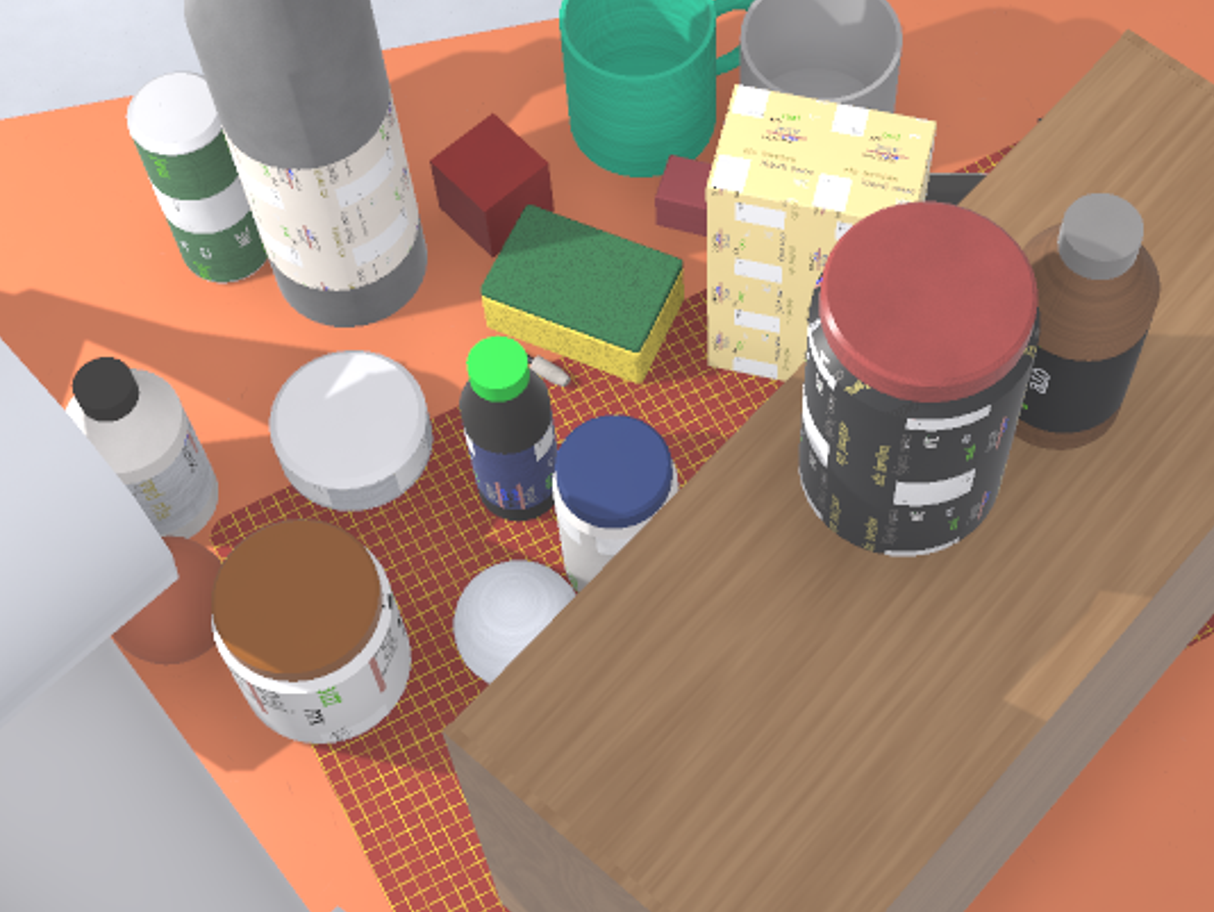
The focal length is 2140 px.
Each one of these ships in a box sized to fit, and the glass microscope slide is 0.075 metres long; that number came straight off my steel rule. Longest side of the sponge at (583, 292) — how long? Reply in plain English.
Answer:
Along its longest axis, the sponge at (583, 292) measures 0.103 metres.
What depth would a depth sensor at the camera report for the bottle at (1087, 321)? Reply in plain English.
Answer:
The depth of the bottle at (1087, 321) is 0.809 metres.
